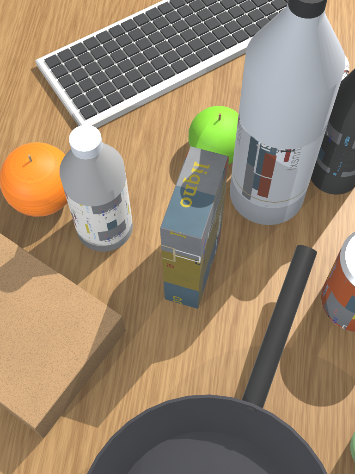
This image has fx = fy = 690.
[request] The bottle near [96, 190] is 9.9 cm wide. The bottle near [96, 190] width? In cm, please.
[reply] 9.9
